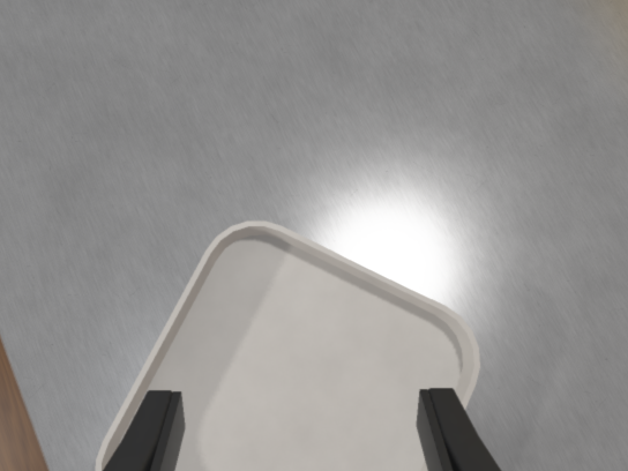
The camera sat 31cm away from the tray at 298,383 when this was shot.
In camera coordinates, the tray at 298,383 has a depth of 31cm.
